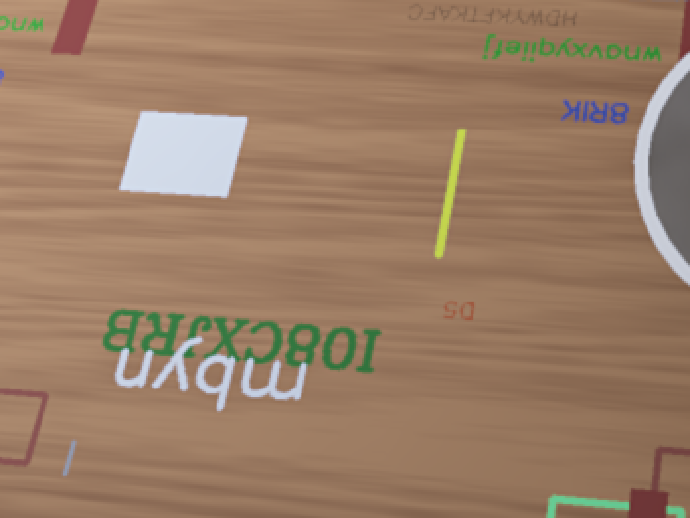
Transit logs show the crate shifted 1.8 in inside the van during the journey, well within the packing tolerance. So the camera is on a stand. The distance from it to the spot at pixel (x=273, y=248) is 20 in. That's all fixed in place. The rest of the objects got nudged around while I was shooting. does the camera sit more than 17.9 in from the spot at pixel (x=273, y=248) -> yes
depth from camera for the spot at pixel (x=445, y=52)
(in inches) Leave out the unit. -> 20.8
